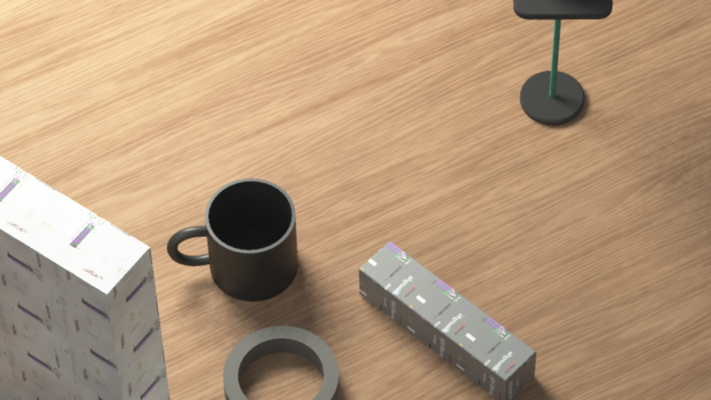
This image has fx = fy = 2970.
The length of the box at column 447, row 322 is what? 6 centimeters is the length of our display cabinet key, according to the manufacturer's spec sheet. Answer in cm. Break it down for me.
Depth ≈ 265.0 cm
Edges: (367, 261), (526, 383)
Apparent size = √((526 − 367)² + (383 − 261)²) = 200 px
Real size = depth × apparent size ÷ focal length = 265.0 × 200 ÷ 2970 = 17.8 cm
